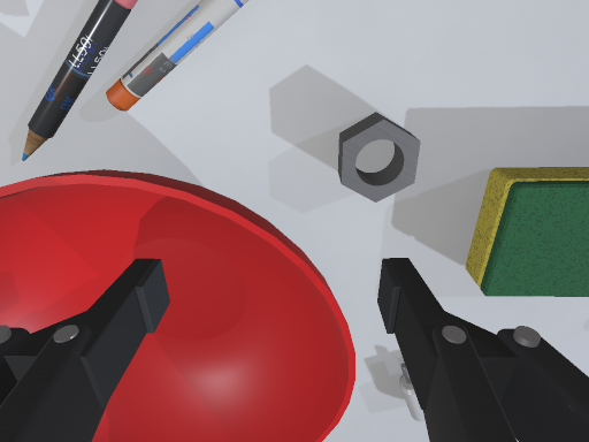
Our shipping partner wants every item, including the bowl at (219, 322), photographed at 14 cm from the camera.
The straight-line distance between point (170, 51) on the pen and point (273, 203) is 8 cm.
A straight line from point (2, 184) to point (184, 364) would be 14.3 cm long.
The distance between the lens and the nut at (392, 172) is 15.5 cm.
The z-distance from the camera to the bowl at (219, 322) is 20.8 cm.
